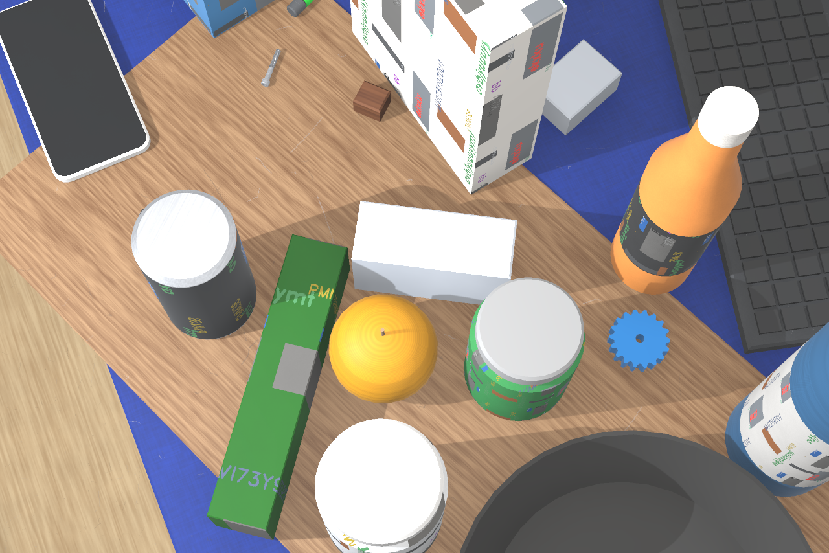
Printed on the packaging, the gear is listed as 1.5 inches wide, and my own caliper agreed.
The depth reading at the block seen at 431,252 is 29.3 inches.
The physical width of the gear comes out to 1.5 inches.
